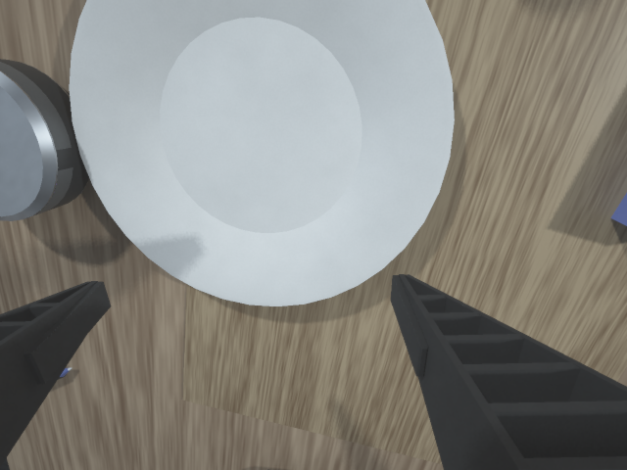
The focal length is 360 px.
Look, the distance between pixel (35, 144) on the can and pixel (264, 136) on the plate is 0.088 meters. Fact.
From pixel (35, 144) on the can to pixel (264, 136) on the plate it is 0.088 meters.
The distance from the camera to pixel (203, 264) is 0.166 meters.
